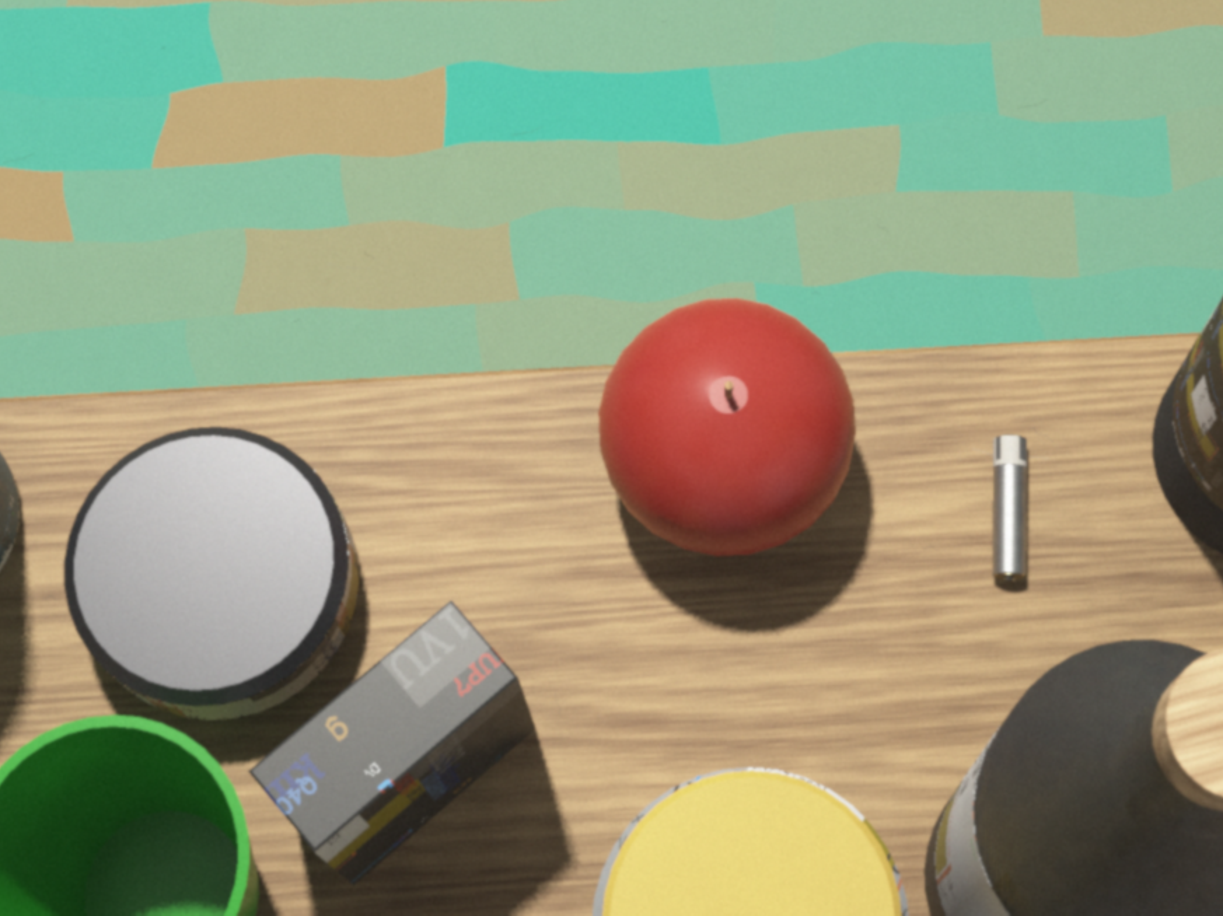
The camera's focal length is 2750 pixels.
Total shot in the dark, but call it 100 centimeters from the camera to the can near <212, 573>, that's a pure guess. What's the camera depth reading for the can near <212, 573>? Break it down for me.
Actual span ≈ 8.8 cm
Edge pixels: (108, 469), (314, 675)
Apparent span = √((314 - 108)² + (675 - 469)²) = 291 px
Distance = focal length · actual span / apparent span = 2750 · 8.8 / 291 = 83.2 cm
